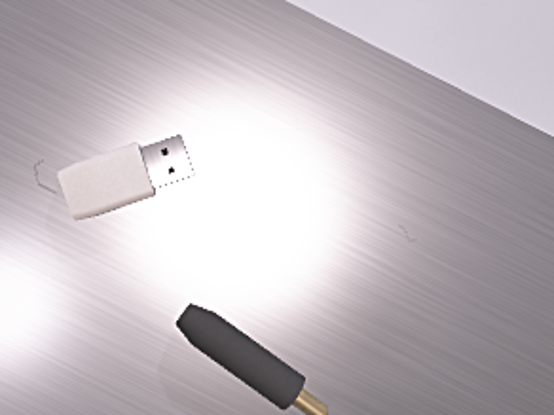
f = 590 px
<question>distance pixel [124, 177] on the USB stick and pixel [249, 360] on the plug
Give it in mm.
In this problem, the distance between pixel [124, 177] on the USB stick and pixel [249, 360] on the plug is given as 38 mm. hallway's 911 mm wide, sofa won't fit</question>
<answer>38 mm, going by the figure you gave.</answer>
